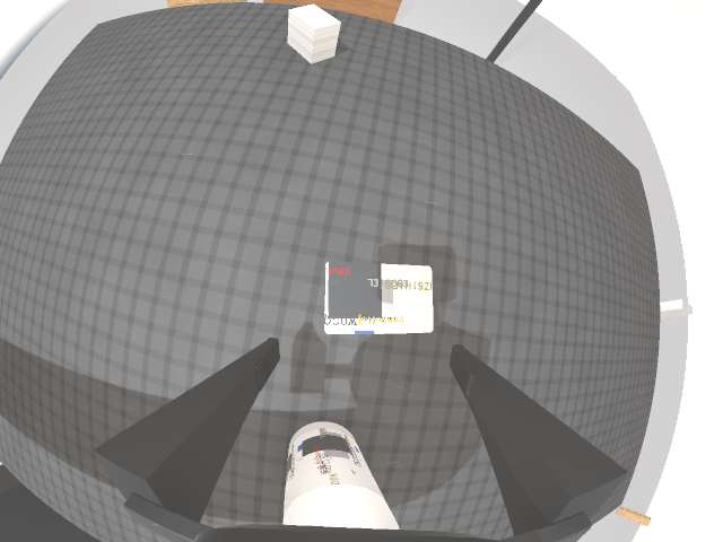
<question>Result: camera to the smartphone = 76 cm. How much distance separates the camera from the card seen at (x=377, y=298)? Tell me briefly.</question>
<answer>That's 21.2 cm.</answer>
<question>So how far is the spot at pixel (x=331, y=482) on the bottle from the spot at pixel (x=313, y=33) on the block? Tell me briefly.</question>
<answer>The distance is about 34.6 cm.</answer>
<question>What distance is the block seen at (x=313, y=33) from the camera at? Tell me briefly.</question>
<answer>About 20.3 cm from the camera.</answer>
